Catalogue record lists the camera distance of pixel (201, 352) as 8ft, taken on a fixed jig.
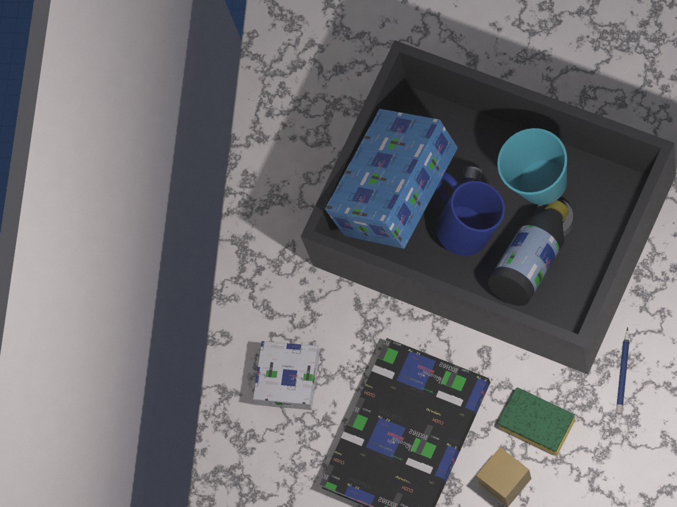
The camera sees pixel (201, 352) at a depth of 8ft.
